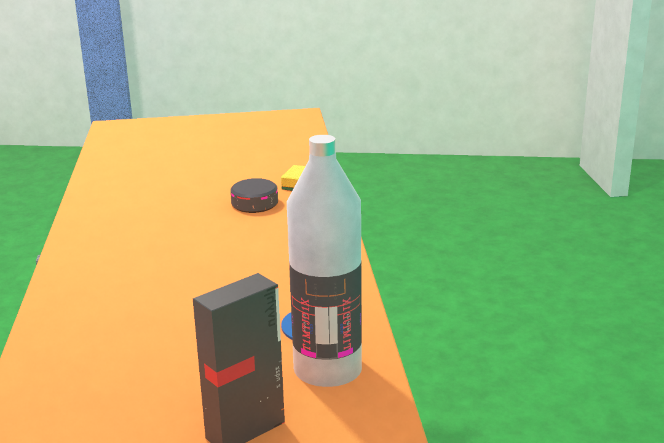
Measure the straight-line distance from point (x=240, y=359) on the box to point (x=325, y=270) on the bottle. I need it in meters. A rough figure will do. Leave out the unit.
0.15
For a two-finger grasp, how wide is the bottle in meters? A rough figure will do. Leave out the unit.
0.09
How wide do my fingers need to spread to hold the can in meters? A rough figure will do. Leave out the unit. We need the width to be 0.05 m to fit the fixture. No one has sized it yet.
0.08
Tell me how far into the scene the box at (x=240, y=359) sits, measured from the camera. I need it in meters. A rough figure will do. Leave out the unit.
1.02
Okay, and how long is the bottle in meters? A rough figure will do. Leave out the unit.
0.32
